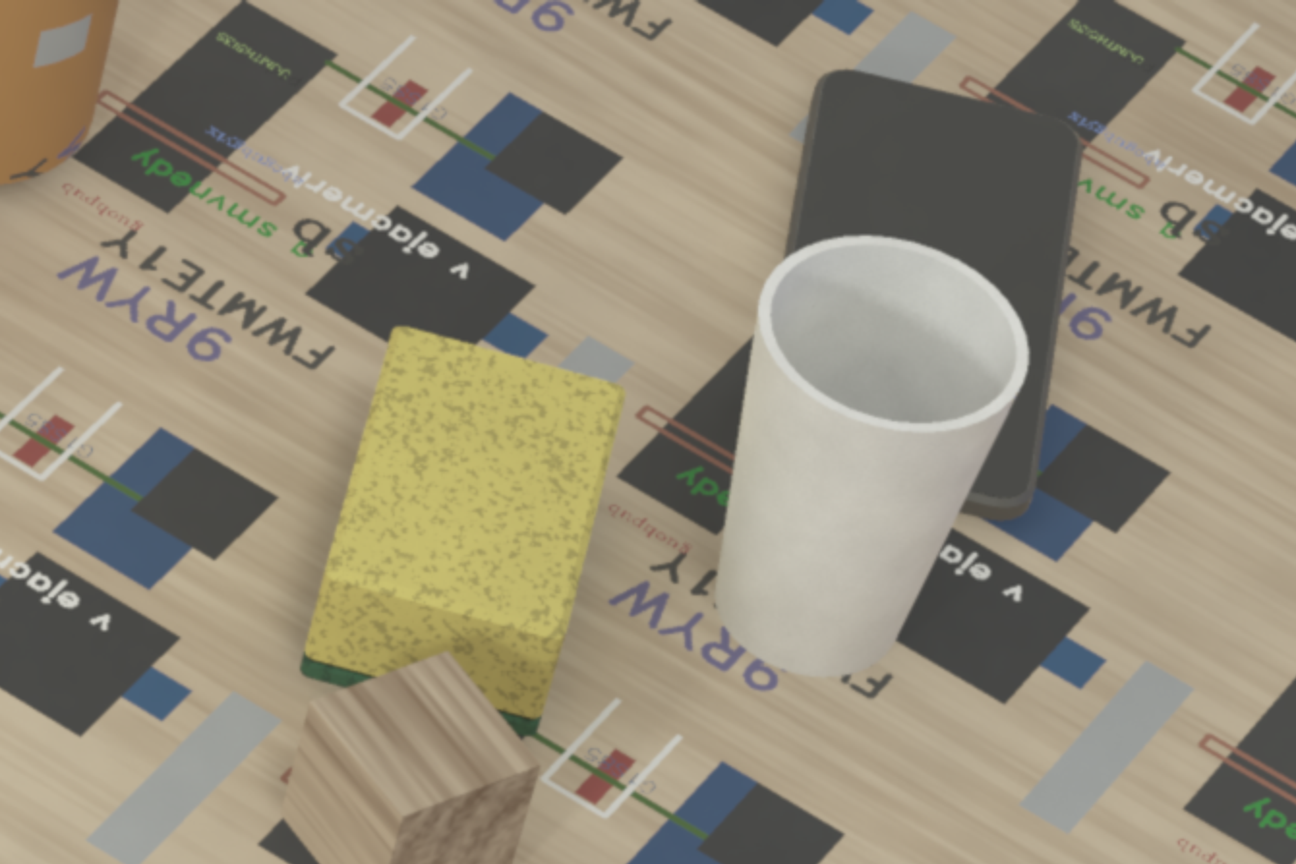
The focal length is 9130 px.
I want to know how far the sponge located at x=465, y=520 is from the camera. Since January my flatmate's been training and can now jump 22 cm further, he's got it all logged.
Close to 229 cm.

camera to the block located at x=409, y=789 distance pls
It's about 222 cm away.

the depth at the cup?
About 226 cm.

